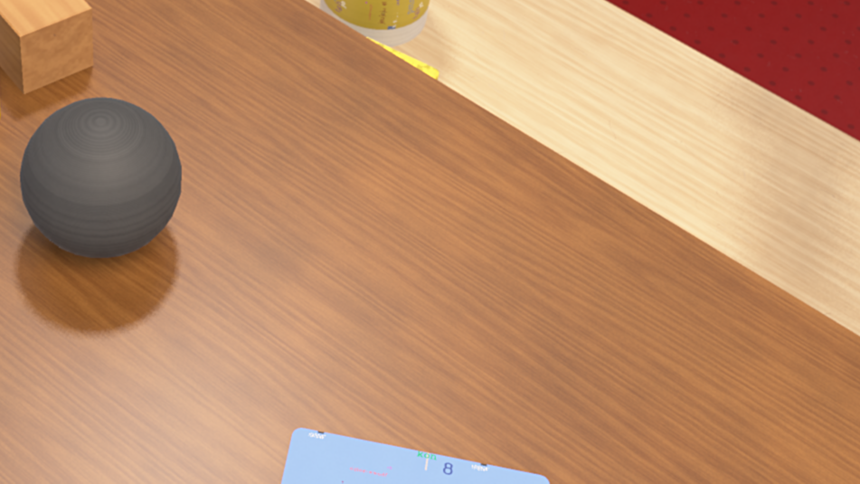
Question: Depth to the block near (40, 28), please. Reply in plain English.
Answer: Somewhere near 23.1 inches.

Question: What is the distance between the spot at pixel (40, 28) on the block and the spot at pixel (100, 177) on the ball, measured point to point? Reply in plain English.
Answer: roughly 3.9 inches

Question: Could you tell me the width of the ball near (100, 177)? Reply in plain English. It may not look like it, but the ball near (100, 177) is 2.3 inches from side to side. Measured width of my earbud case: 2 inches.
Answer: 2.3 inches wide.

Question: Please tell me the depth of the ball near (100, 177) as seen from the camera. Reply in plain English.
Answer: The depth is 21.4 inches.

